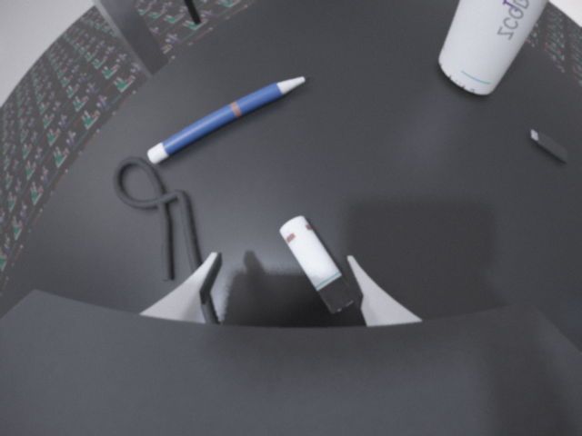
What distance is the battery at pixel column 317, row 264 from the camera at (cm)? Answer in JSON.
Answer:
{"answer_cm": 12.5}
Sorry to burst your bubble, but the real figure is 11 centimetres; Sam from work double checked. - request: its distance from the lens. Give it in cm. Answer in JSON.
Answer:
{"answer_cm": 11}
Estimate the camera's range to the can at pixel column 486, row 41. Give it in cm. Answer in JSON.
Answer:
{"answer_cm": 9.7}
